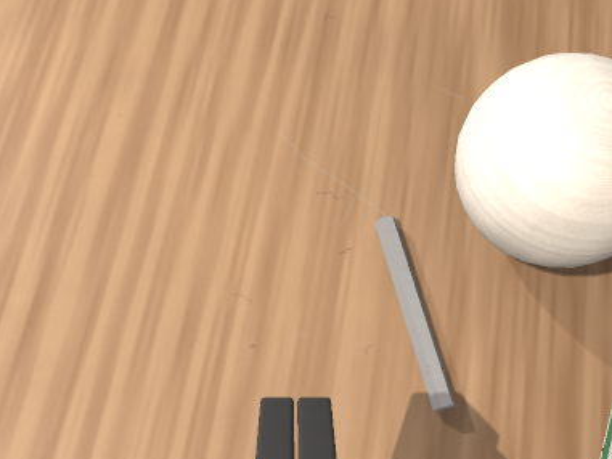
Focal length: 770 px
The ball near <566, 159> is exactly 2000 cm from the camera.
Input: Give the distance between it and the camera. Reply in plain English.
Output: It looks closer to 22.6 cm, so I'd double-check that 2000 cm.
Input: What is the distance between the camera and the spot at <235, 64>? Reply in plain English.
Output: Close to 30.7 cm.
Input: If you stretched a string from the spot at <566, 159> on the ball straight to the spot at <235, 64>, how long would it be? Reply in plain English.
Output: About 13.9 cm.
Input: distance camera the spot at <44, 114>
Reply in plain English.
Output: Roughly 28.9 cm.
